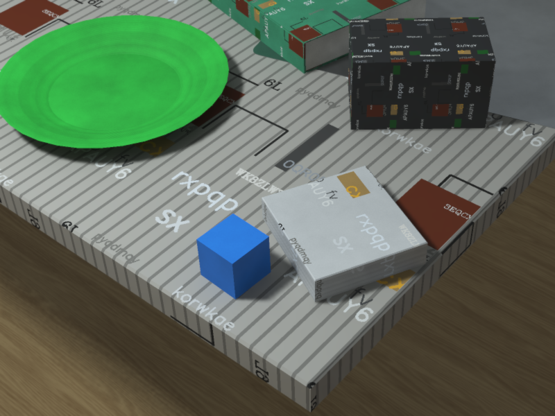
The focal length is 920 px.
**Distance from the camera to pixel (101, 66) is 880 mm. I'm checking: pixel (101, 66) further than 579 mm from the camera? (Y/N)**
Y

